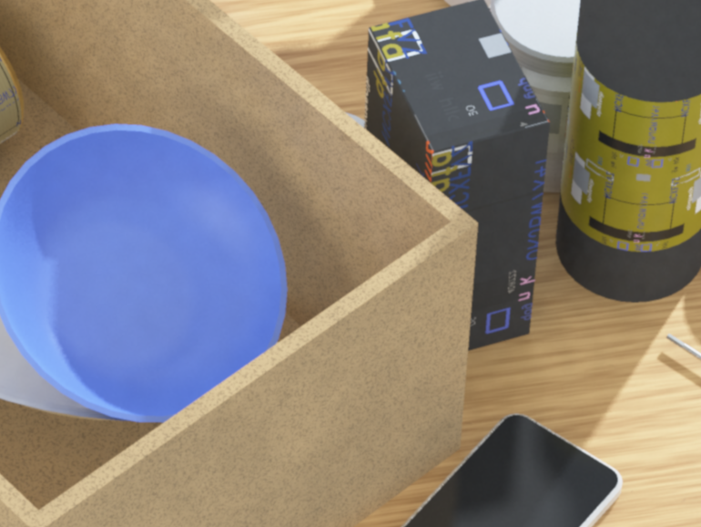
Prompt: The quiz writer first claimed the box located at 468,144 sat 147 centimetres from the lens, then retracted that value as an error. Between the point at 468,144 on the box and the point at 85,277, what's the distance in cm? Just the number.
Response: 19

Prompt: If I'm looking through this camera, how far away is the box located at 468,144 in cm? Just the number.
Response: 186

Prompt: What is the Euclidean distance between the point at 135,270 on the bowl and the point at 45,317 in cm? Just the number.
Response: 5

